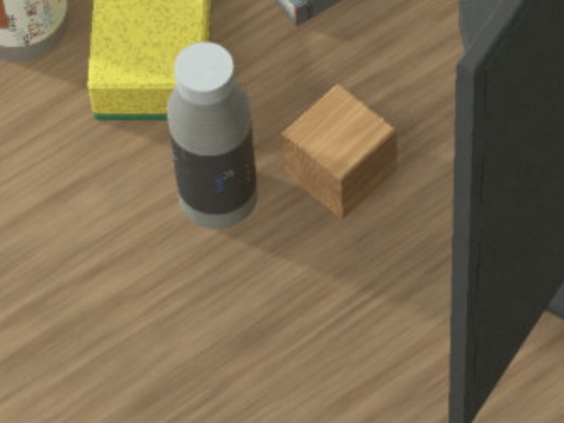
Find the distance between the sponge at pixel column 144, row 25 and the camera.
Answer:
1.6 metres
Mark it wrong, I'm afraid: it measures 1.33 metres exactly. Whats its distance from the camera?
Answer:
1.33 metres
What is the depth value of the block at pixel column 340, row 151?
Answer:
1.28 metres
